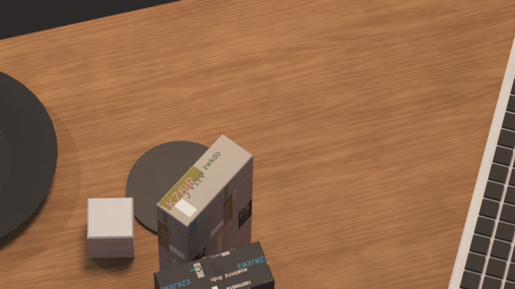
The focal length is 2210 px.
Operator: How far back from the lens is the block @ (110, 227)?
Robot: 1.95 metres from the camera.
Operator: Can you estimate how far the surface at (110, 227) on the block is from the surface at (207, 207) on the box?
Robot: About 0.16 metres apart.
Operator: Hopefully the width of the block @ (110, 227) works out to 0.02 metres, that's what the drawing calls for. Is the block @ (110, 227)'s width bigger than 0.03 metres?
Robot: yep
